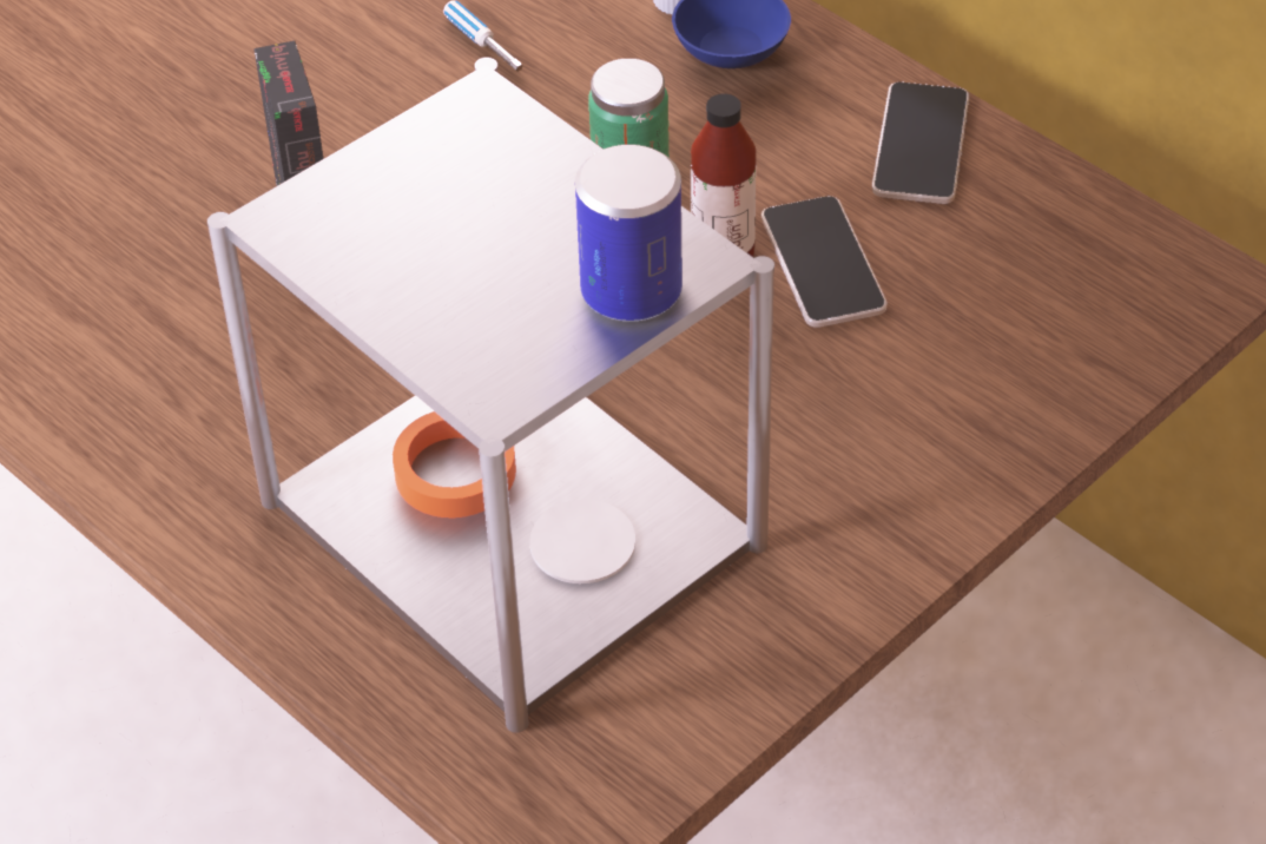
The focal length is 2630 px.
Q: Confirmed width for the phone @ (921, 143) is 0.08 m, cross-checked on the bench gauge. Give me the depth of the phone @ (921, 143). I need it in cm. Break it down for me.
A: Physical size = 8.0 cm (your figure)
Edges: (881, 136), (960, 148)
Size in the image = √((960 − 881)² + (148 − 136)²) = 80 px
Distance = focal length × physical size ÷ size in the image = 2630 × 8.0 ÷ 80 = 263.0 cm
